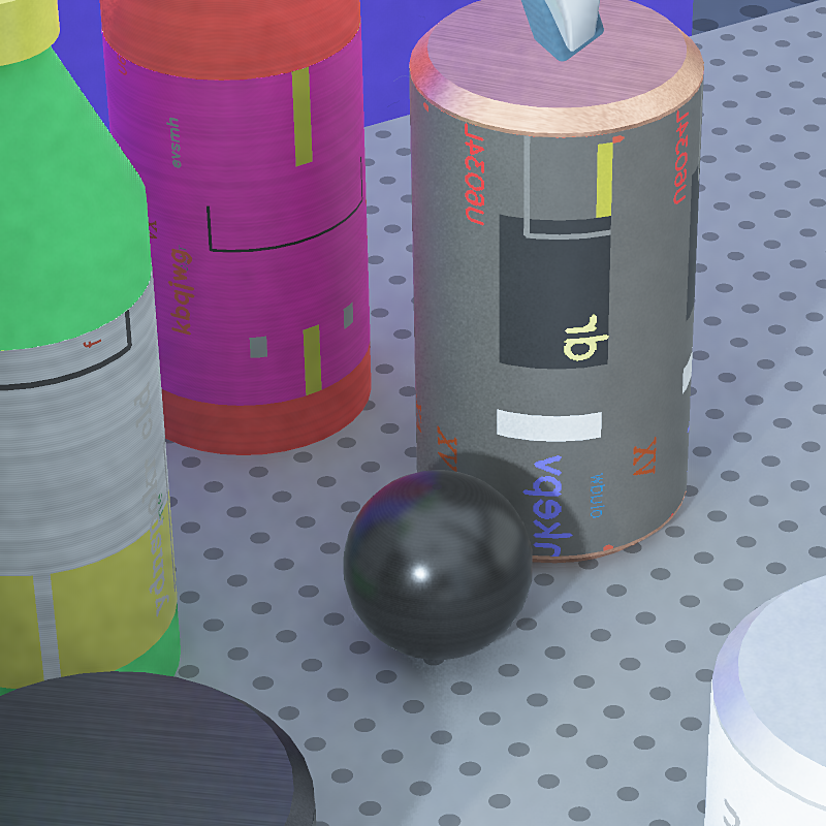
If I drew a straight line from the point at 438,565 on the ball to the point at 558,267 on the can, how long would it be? 7.1 centimetres.
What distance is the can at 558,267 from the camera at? 66.5 centimetres.
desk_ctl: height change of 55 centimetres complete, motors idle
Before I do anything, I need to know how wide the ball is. 4.2 centimetres.
